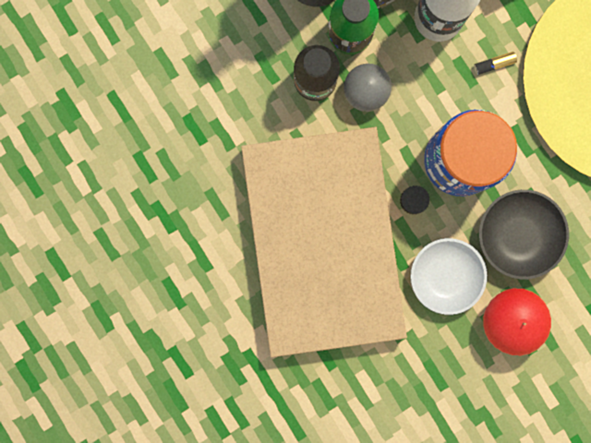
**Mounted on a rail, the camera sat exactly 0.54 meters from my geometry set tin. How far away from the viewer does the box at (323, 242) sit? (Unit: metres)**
Along the camera's viewing axis, the box at (323, 242) is 1.33 meters out.

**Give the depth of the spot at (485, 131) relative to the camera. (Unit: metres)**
The spot at (485, 131) is at a depth of 1.23 meters.

